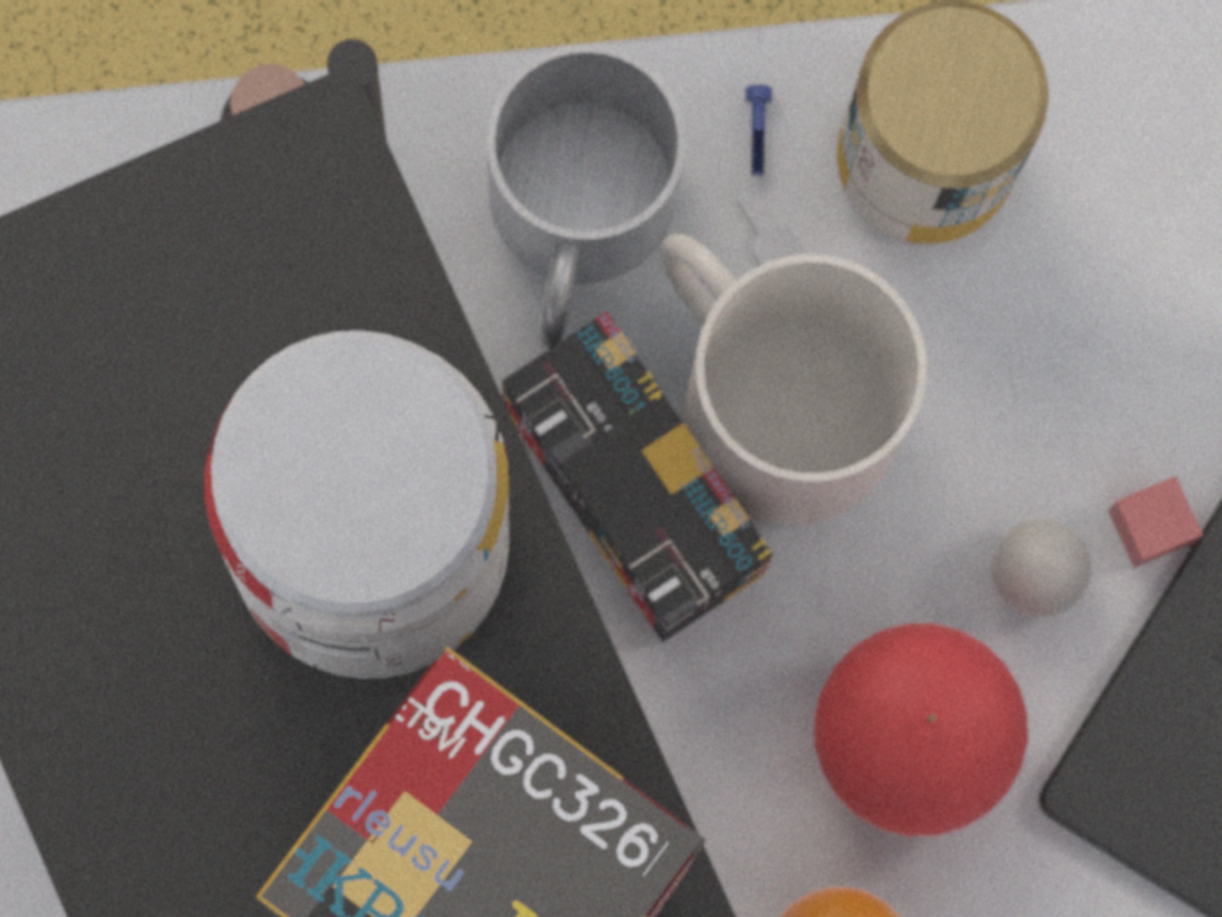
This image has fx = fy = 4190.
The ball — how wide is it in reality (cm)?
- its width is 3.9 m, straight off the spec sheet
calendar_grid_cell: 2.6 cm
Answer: That 3.9 m doesn't fit this picture. I'd estimate 3.9 cm.
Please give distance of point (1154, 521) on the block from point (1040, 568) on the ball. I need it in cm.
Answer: They're about 5.3 cm apart.
